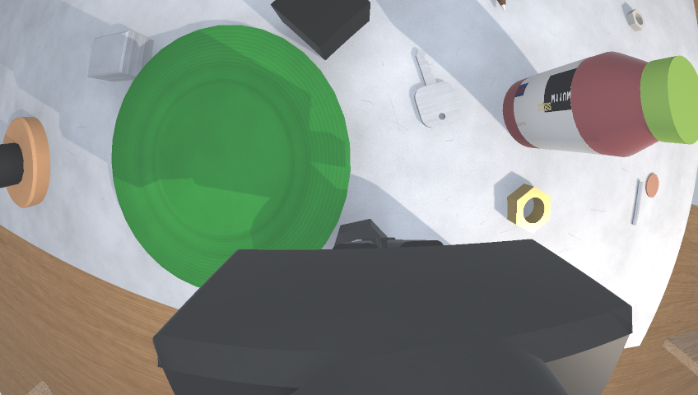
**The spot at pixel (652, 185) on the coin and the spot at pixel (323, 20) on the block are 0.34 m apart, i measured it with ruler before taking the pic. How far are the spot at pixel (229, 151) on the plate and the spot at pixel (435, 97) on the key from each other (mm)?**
~153 mm

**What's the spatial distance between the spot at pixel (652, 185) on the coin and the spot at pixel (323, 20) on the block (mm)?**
340 mm

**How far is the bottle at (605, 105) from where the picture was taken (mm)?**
~99 mm

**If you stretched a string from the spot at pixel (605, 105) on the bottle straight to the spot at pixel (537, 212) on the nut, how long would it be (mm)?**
~126 mm

